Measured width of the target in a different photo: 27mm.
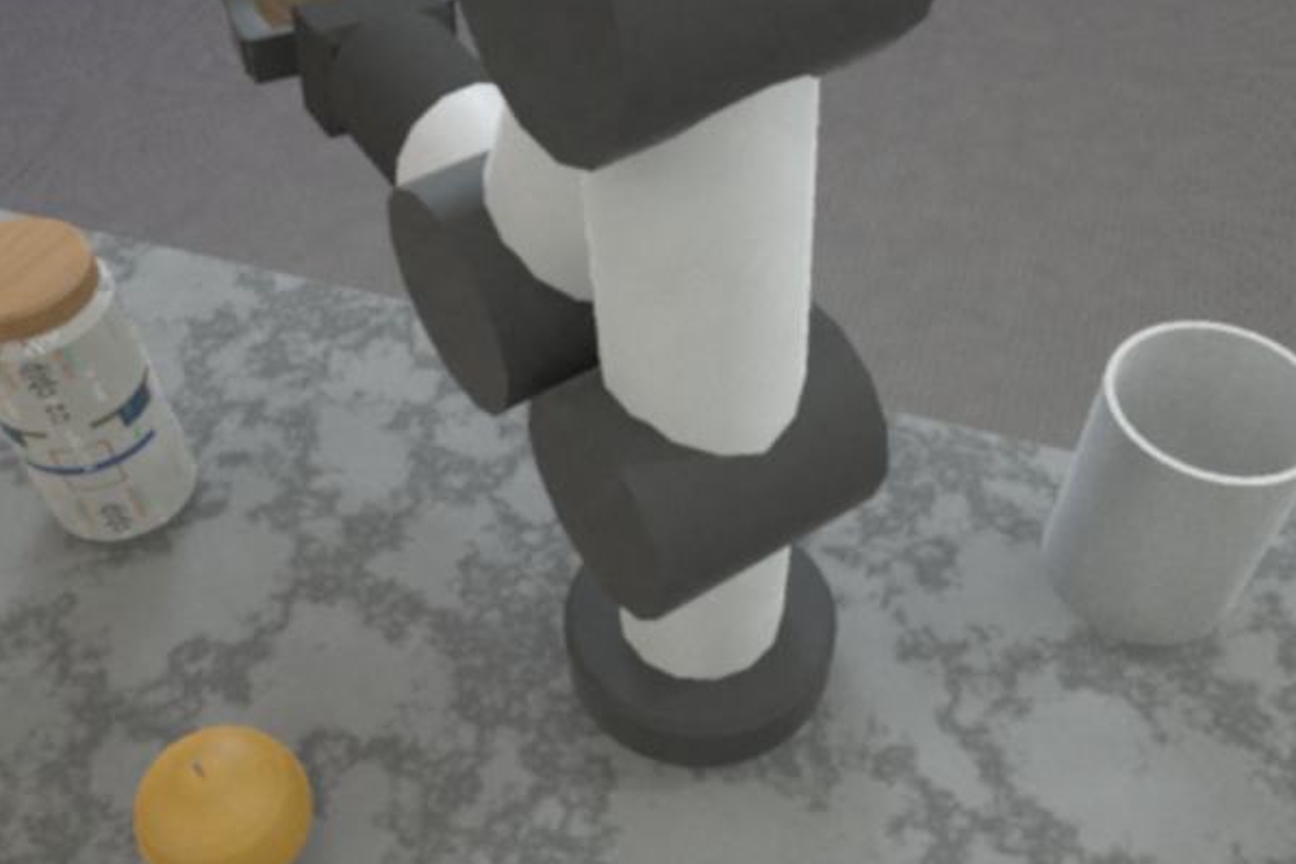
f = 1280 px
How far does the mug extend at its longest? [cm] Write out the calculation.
Distance from the camera ≈ 56.0 cm
Edge pixels: (1089, 621), (1260, 336)
Size in the image = √((1260 - 1089)² + (621 - 336)²) = 332 px
Actual size = distance from the camera × size in the image / focal length = 56.0 × 332 / 1280 = 14.5 cm
